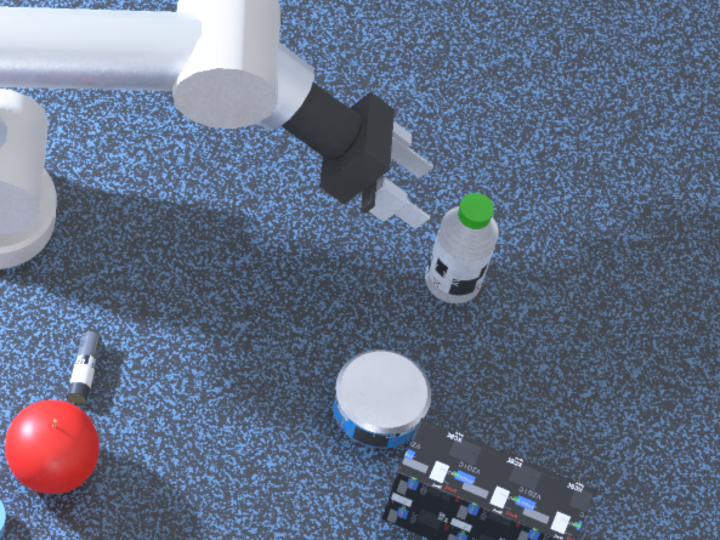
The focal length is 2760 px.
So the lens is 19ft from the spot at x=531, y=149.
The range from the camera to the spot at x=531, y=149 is 19ft.
